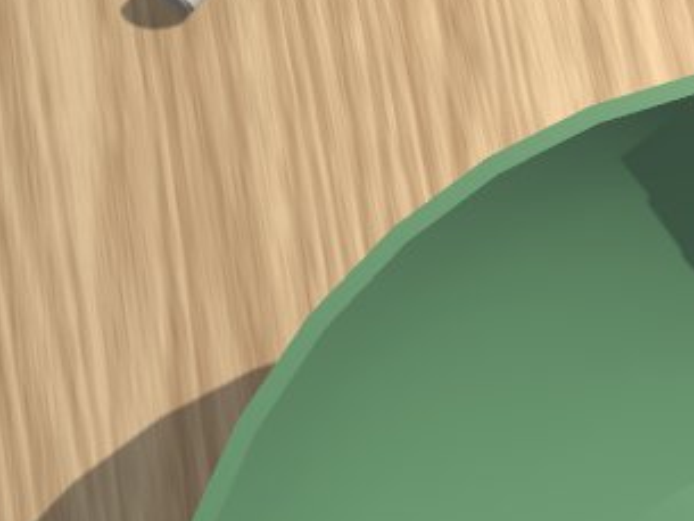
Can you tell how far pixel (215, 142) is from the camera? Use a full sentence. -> Along the camera's viewing axis, pixel (215, 142) is 23.8 cm out.
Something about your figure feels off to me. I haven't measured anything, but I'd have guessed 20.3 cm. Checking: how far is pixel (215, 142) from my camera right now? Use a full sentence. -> Along the camera's viewing axis, pixel (215, 142) is 23.8 cm out.
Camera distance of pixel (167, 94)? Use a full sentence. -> Pixel (167, 94) is at a depth of 24.2 cm.
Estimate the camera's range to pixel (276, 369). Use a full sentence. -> Pixel (276, 369) is at a depth of 16 cm.
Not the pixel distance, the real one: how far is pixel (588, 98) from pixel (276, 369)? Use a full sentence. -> The 3D distance between pixel (588, 98) and pixel (276, 369) comes to 10.5 cm.
